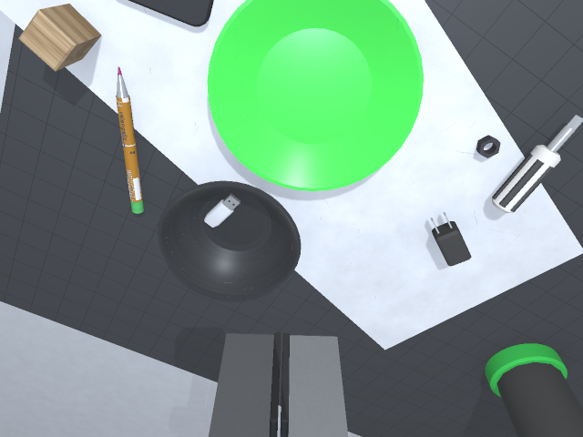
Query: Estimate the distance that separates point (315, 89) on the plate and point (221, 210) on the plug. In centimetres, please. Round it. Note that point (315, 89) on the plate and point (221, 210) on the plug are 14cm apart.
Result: 14cm
